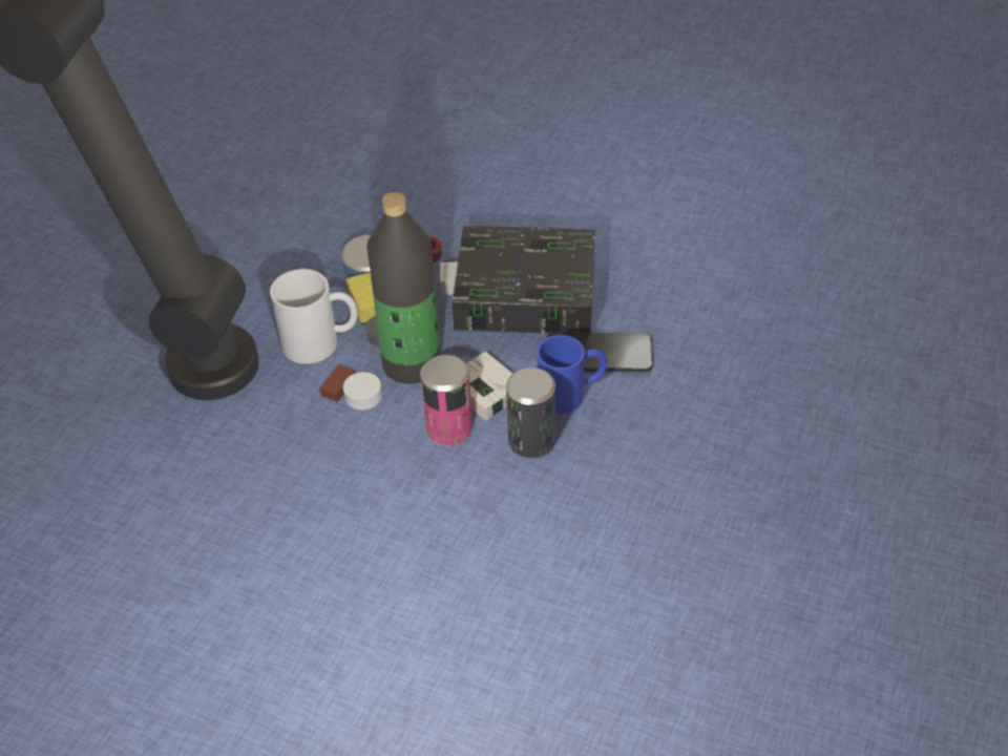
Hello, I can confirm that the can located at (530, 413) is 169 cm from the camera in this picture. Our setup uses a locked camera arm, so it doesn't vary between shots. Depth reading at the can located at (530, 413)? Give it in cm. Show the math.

Depth ≈ 169.0 cm, as given
No estimate is needed, so the answer is 169.0 cm.
